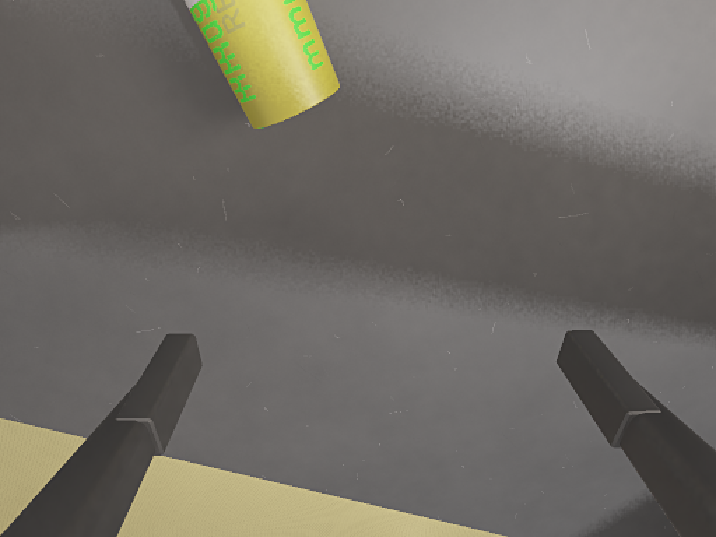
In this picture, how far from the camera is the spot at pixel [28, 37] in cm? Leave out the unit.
13.6
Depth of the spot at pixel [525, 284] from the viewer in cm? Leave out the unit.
20.6
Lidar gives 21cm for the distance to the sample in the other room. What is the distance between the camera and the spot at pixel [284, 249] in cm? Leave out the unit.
18.6
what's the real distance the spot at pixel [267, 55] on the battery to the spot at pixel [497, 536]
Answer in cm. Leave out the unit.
280.7
